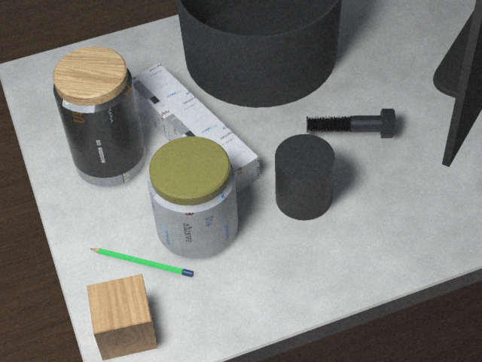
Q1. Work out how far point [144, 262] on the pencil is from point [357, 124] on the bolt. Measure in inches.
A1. 11.6

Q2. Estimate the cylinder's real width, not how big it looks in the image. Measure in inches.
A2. 2.4

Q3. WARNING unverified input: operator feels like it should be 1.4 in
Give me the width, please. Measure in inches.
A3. 2.4

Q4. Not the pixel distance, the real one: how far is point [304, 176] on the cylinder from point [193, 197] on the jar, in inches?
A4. 5

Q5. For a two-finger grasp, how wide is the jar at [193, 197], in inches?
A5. 3.4

